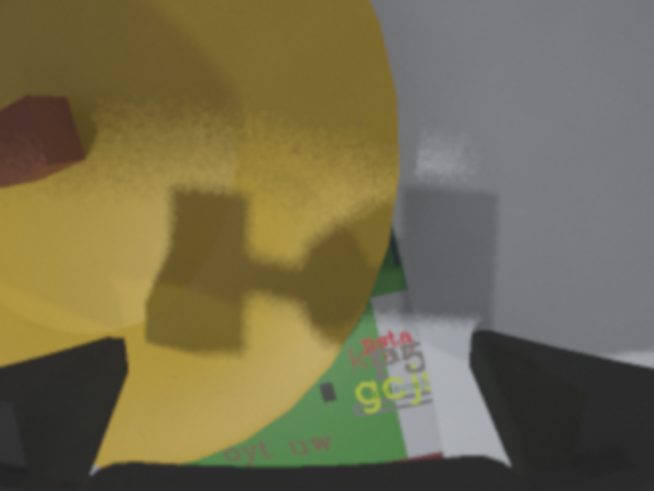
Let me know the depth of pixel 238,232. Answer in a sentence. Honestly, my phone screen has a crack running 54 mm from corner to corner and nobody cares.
It's about 168 mm away.

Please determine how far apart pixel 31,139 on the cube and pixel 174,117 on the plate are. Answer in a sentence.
That's roughly 45 mm.

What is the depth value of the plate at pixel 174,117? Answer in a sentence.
The camera is 165 mm from the plate at pixel 174,117.

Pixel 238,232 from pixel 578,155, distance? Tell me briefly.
Somewhere around 106 mm.

